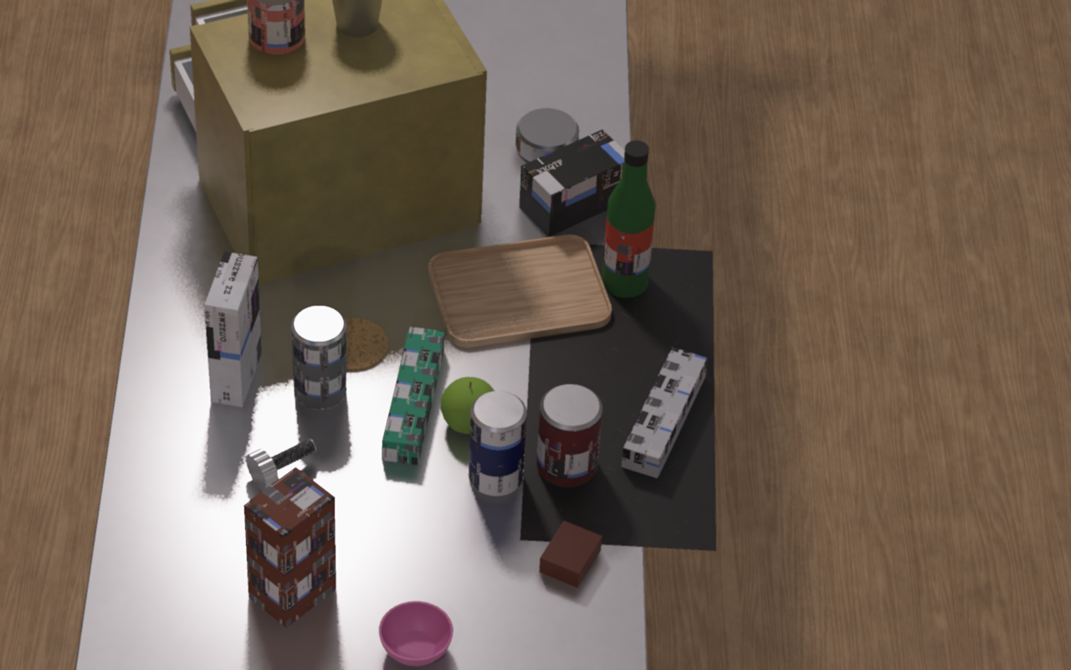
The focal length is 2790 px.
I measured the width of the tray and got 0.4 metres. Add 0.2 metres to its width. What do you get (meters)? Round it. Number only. 0.6
